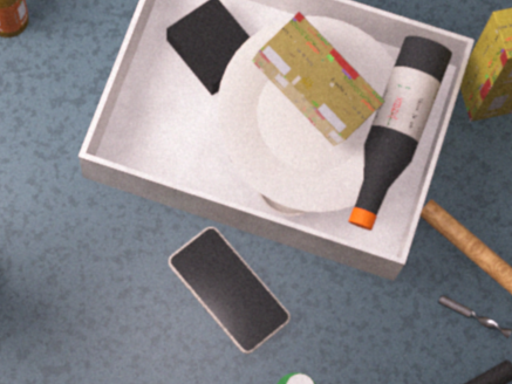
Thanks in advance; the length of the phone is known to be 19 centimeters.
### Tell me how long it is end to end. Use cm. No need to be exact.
19 centimeters.

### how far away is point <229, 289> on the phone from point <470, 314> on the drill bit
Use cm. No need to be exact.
Around 36 centimeters.

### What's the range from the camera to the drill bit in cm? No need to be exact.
Around 197 centimeters.

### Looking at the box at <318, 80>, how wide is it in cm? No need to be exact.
Around 10 centimeters.

